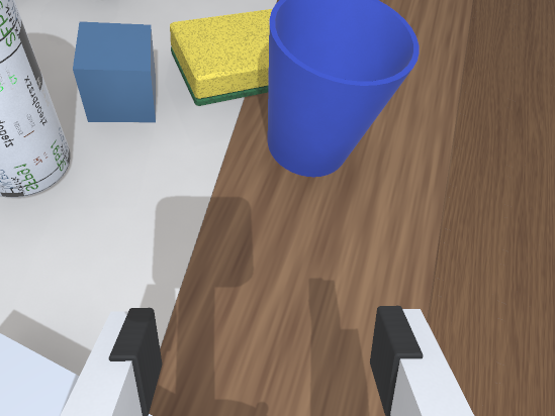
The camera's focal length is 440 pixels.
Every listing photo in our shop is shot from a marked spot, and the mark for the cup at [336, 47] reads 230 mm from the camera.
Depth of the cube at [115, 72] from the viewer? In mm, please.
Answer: The camera is separated from the cube at [115, 72] by 210 mm.
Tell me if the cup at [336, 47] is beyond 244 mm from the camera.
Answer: Nope.
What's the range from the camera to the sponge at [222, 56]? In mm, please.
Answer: The sponge at [222, 56] has a depth from the camera of 248 mm.
